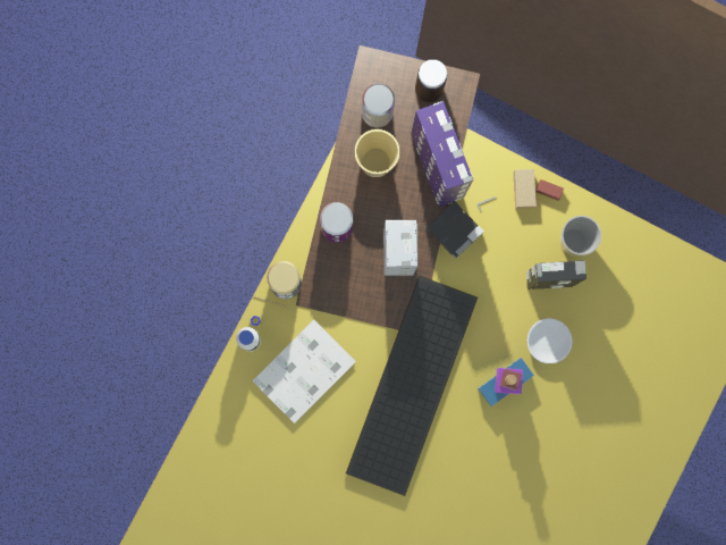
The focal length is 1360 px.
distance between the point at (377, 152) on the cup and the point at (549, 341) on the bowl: 1.7 ft
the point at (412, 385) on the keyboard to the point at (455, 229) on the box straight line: 1.1 ft
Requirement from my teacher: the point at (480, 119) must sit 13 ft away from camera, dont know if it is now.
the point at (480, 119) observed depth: 12.4 ft
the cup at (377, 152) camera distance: 9.3 ft
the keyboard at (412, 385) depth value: 9.1 ft
